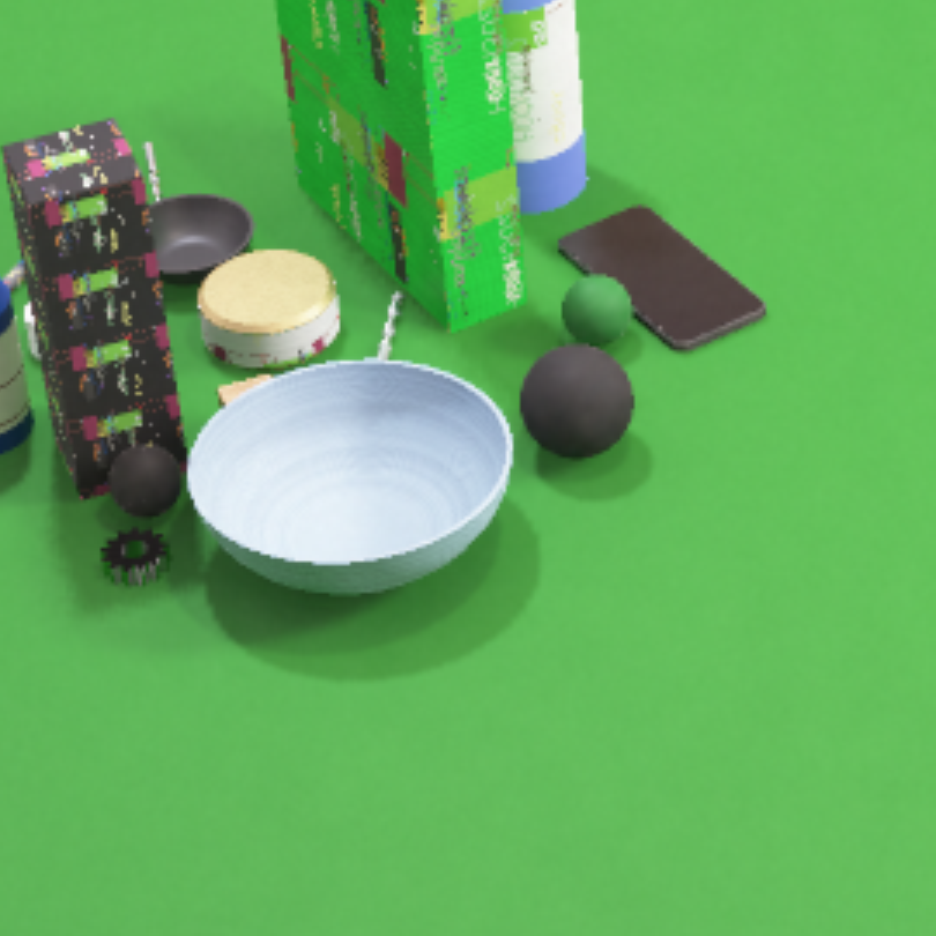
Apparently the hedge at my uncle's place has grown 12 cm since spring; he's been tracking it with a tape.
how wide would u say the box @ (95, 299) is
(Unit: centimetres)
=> 7 cm
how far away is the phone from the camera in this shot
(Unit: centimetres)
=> 245 cm
